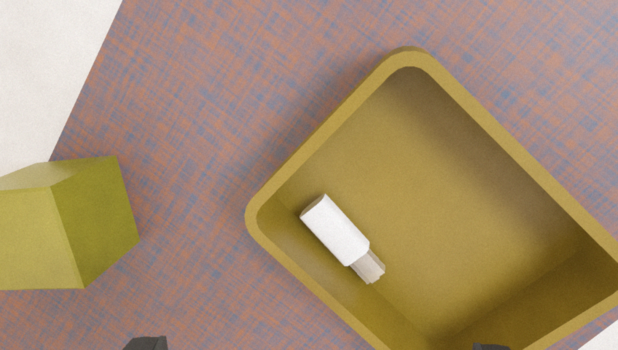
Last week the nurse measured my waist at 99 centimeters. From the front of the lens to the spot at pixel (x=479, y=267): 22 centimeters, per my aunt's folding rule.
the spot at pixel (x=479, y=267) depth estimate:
22 centimeters.
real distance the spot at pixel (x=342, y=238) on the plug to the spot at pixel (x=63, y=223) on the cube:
12.9 centimeters.
